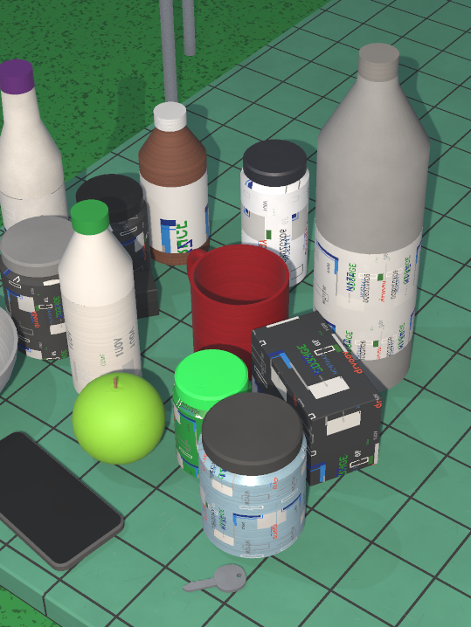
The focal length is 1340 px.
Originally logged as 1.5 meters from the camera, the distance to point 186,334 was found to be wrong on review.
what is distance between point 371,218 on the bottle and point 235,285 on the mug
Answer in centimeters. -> Around 21 cm.
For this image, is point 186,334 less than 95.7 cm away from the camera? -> nope
